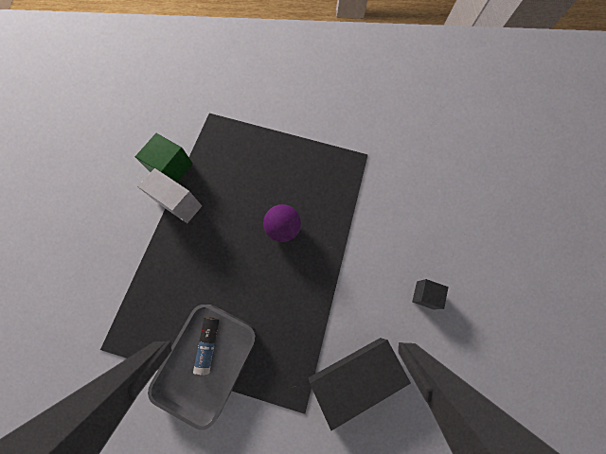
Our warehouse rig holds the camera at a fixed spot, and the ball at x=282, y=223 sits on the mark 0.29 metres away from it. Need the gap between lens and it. 0.29 metres
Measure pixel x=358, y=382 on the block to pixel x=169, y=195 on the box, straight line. 0.263 metres
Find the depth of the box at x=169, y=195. 0.292 metres
